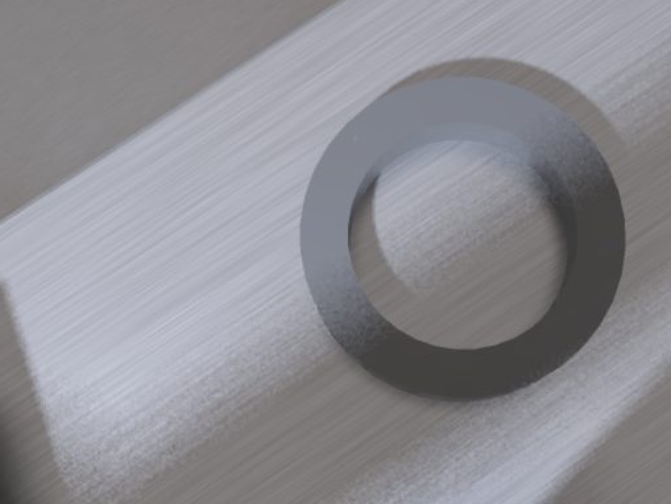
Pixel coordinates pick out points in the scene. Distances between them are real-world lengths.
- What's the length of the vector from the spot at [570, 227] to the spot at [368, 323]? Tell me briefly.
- I'd say 7.8 cm.
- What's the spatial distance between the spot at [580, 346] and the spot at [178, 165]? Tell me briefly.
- My estimate is 15.3 cm.
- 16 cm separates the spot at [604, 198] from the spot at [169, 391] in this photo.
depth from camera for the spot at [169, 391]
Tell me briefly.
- The depth is 45.8 cm.
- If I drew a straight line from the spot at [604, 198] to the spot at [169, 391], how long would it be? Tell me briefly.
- 16 cm
